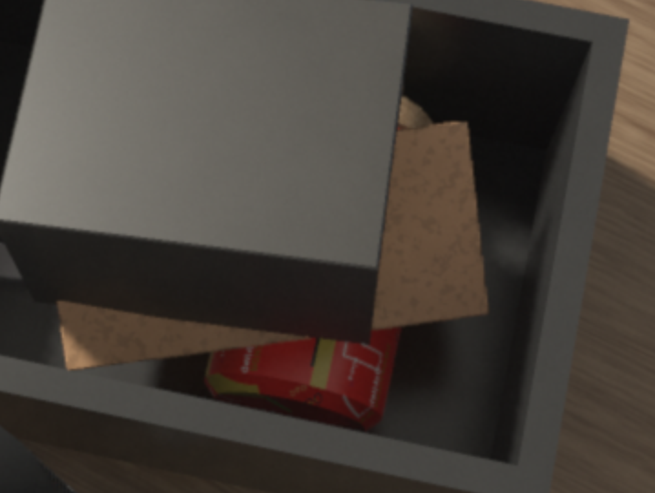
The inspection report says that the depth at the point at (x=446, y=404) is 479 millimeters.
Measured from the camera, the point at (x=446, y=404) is 479 millimeters away.
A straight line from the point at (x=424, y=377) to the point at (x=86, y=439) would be 115 millimeters long.
